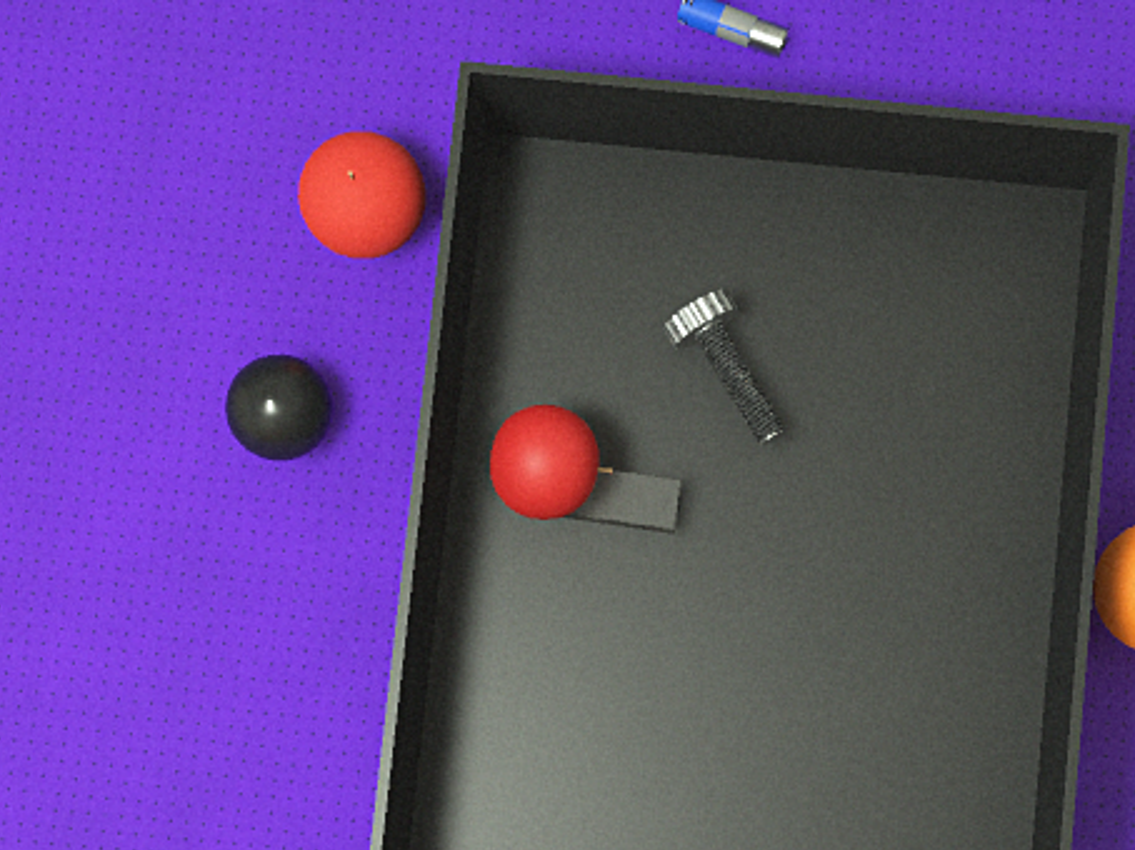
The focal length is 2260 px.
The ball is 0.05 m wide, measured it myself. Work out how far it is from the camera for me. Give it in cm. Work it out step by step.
True span = 5.0 cm, as given
Edge pixels: (226, 407), (333, 407)
Apparent span = 333 - 226 = 107 px
Distance = focal length * true span / apparent span = 2260 * 5.0 / 107 = 105.6 cm
